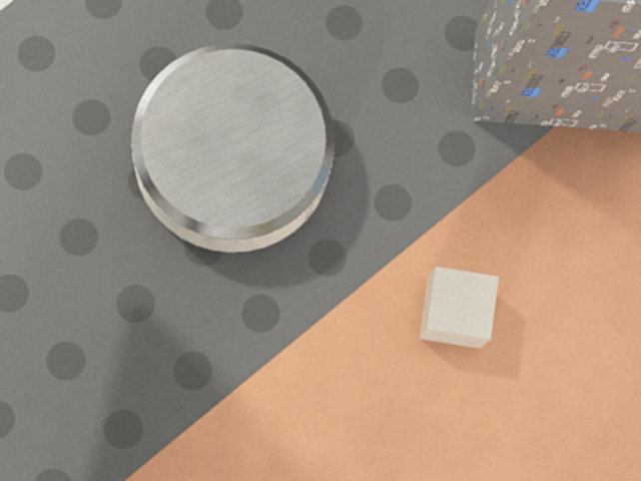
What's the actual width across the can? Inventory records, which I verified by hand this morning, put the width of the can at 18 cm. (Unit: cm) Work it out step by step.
Actual size = 18.0 cm, as given
Answer: 18.0 cm
